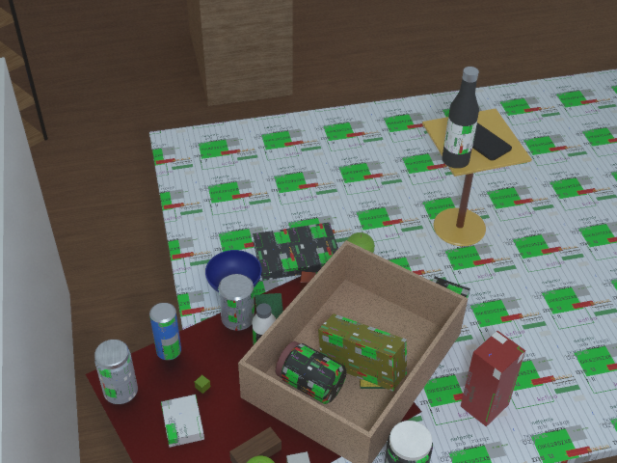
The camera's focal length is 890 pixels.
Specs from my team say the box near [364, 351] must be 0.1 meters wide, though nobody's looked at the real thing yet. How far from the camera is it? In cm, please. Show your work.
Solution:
Physical span ≈ 10.9 cm
Opposite edges: (353, 375), (371, 327)
Span in pixels = sqrt((371 - 353)^2 + (375 - 327)^2) = 51 px
Distance from the camera = focal length * physical span / span in pixels = 890 * 10.9 / 51 = 190.2 cm
